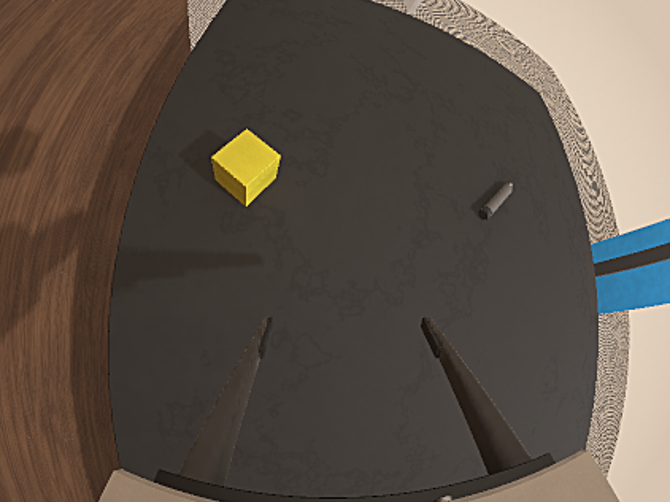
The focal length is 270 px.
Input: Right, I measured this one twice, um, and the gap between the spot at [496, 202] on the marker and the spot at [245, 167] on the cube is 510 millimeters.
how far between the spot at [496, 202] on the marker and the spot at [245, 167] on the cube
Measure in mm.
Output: 510 millimeters
